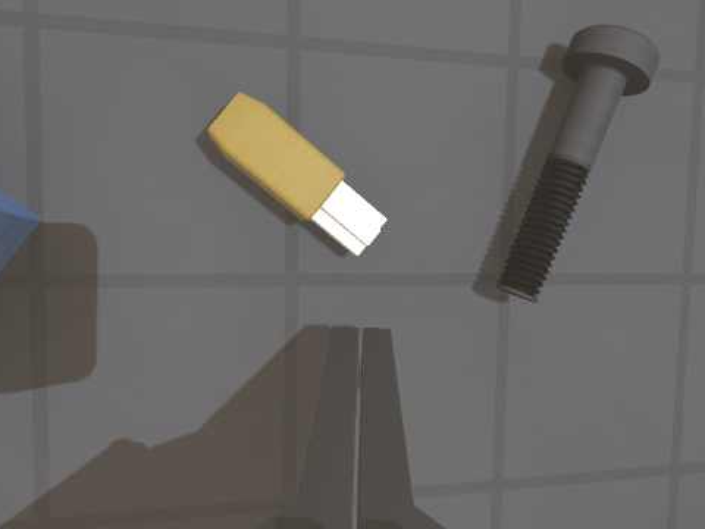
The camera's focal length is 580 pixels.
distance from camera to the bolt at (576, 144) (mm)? Roughly 144 mm.
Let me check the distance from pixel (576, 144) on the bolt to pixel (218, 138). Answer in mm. Roughly 88 mm.
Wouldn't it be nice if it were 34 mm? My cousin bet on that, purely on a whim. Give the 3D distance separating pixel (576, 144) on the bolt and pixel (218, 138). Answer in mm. Roughly 88 mm.
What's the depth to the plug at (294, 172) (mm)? Roughly 133 mm.
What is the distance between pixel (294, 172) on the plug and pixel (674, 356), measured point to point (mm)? Roughly 129 mm.
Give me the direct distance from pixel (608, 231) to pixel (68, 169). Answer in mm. Roughly 145 mm.
